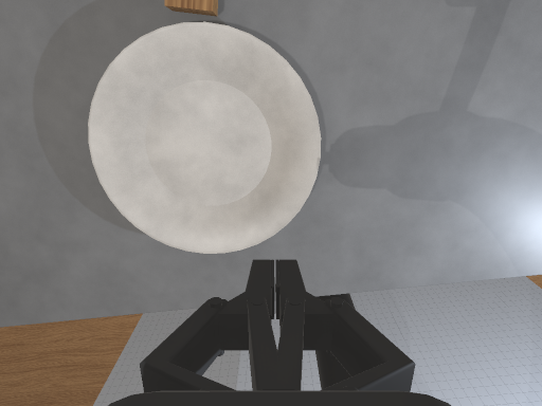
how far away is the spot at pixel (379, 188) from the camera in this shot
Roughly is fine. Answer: 0.38 metres
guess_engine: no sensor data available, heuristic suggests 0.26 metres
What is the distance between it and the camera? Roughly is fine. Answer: 0.38 metres
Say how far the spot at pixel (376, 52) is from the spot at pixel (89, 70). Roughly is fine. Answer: 0.27 metres
